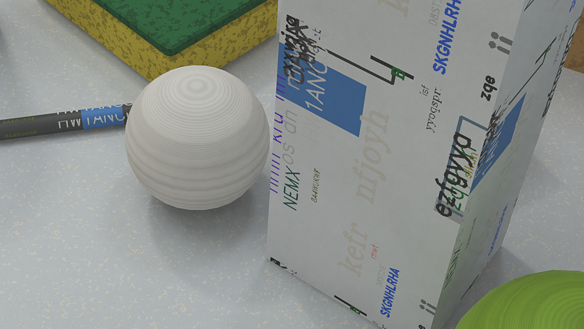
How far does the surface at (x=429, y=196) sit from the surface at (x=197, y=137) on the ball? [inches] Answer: 3.8 in
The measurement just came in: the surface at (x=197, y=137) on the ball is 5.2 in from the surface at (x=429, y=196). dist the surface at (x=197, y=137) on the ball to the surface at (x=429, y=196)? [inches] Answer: 5.2 in
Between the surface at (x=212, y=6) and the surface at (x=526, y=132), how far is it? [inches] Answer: 9.2 in
